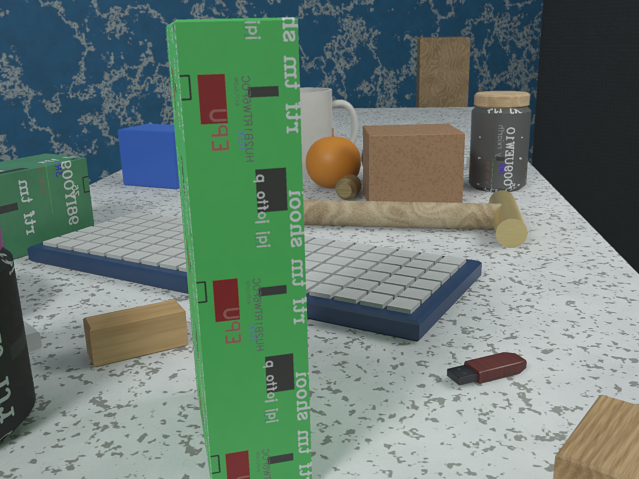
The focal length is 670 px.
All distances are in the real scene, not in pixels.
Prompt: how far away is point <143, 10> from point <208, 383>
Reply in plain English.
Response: It comes to 2522 millimeters.

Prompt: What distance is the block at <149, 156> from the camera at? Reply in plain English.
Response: 848 millimeters, roughly.

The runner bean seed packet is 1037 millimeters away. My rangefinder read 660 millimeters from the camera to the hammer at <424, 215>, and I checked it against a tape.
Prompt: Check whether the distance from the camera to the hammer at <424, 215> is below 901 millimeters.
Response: yes

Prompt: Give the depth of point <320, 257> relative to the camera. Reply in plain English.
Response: 539 millimeters.

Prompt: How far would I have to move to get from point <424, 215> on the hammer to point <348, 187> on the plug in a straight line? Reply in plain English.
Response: Straight line: 150 millimeters.

